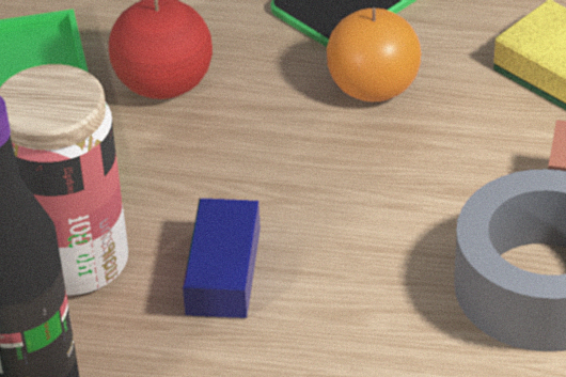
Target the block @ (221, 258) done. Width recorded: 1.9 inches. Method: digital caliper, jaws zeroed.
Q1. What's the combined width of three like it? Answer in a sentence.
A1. Going by the figure you gave, it's 5.7 inches.

